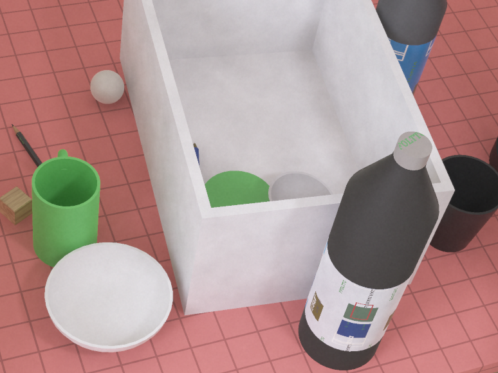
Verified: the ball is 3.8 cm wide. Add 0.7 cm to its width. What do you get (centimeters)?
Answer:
4.5 cm
